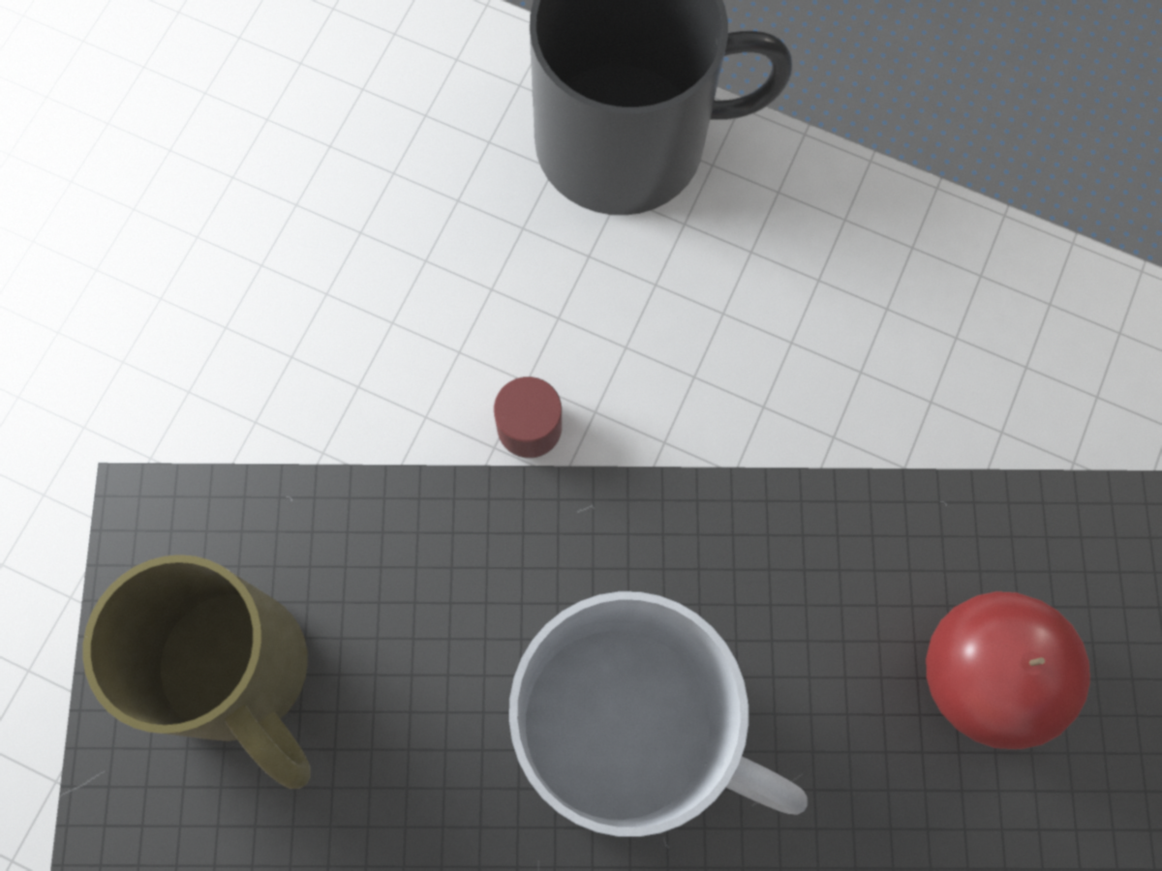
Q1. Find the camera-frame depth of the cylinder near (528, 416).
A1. ~56.9cm

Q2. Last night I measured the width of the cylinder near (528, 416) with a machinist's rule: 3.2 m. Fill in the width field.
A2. Roughly 3.2cm. The 3.2 m figure must have the wrong number or unit.

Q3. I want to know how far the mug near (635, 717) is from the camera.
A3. ~55.8cm

